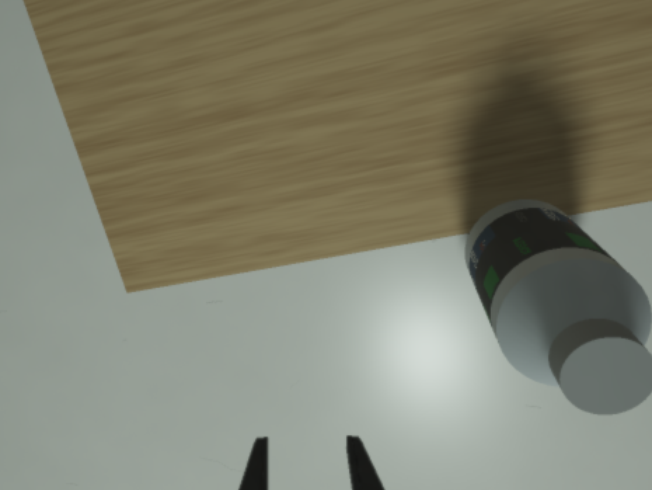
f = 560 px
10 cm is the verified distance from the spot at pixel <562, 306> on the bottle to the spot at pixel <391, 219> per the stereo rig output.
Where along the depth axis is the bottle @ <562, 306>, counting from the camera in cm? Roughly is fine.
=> Depth: 19 cm.
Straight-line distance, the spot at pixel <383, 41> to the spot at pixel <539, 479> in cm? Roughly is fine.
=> It comes to 25 cm.
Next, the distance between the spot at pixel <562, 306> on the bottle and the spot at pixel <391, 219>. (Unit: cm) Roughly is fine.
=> Straight line: 10 cm.
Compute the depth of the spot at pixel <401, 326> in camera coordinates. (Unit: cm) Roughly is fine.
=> The camera is 30 cm from the spot at pixel <401, 326>.
